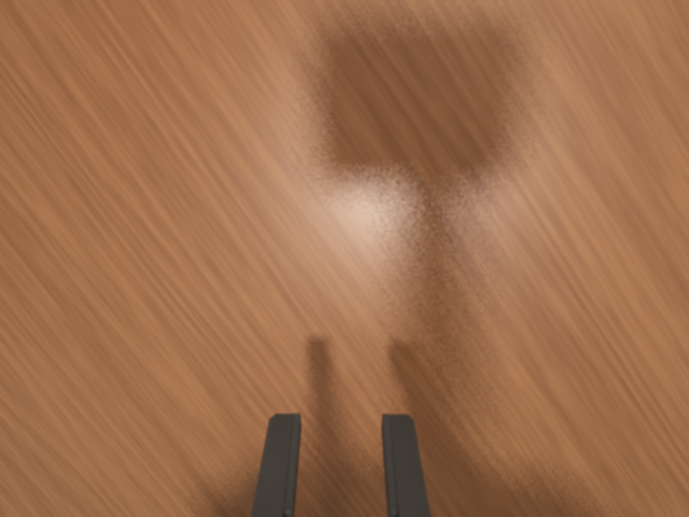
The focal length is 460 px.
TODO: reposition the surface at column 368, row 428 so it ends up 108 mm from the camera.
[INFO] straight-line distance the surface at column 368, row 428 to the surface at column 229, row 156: 94 mm.
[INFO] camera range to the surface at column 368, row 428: 147 mm.
